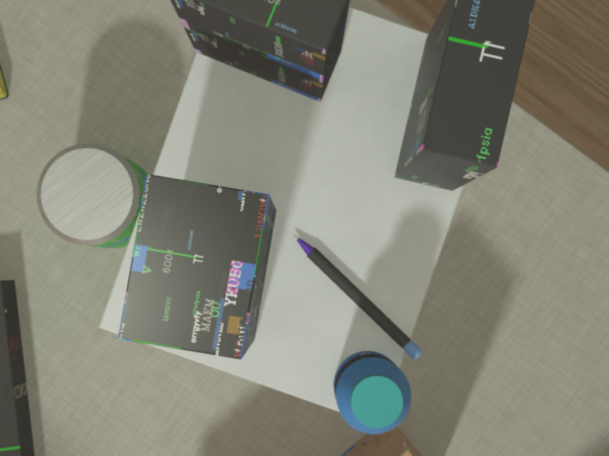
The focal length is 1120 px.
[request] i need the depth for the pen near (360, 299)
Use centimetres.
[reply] 73.9
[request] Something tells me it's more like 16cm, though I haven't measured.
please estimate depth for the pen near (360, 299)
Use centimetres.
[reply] 73.9
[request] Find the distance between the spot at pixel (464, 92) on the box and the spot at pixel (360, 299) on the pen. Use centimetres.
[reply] 20.4
